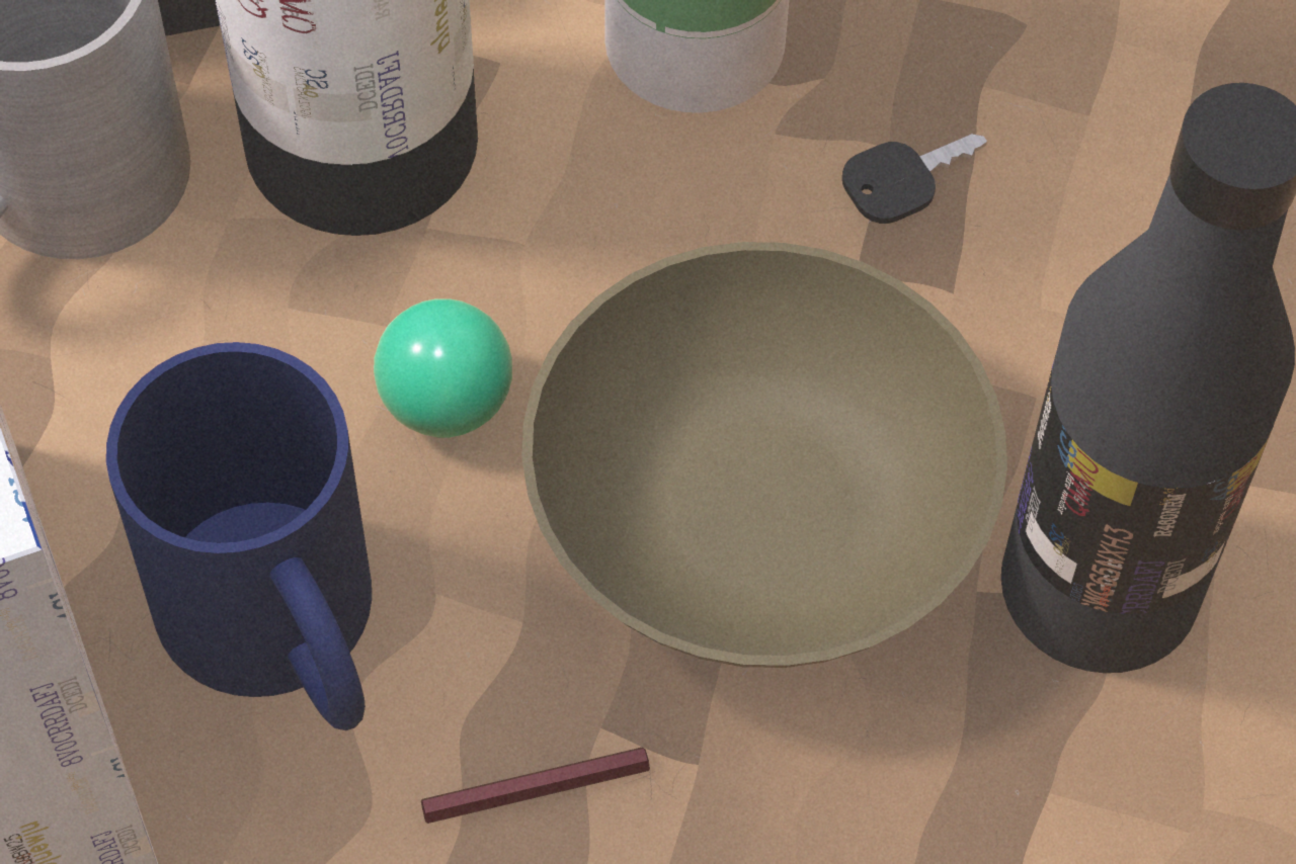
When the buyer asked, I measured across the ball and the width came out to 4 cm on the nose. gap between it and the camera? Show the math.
Physical size = 4.0 cm (from the question)
Endpoints: (374, 367), (511, 367)
Size in pixels = 511 - 374 = 137 px
Focal length ≈ 2950 px
Distance = focal length · physical size / size in pixels = 2950 · 4.0 / 137 = 86.1 cm
